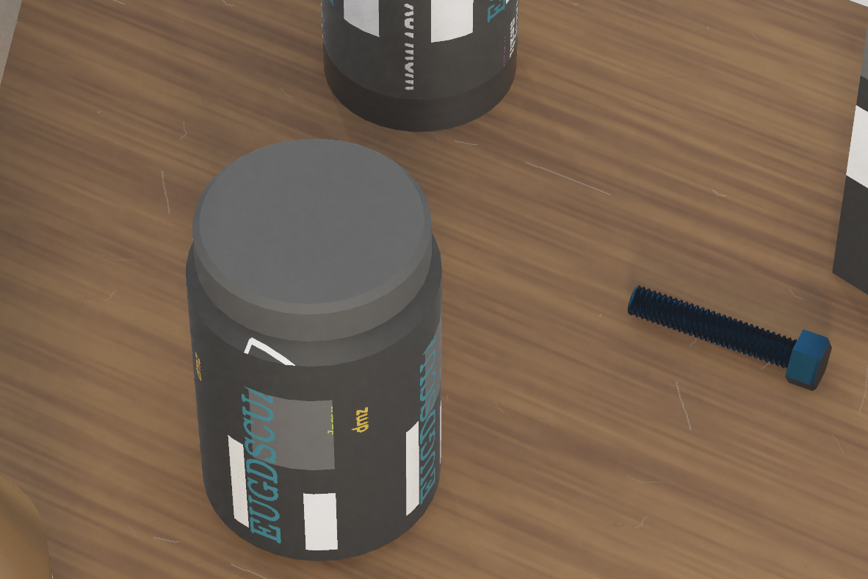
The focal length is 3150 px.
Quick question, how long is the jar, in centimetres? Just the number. 12.5
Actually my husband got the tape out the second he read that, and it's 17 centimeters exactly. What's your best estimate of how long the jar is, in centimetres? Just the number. 17
